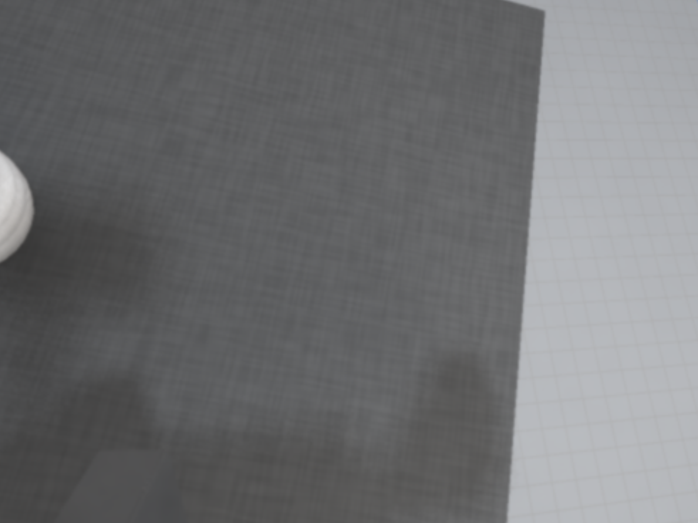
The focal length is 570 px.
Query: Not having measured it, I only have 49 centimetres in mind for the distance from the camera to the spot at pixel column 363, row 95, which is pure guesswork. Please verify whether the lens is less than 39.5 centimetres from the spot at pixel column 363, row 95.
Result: Yes
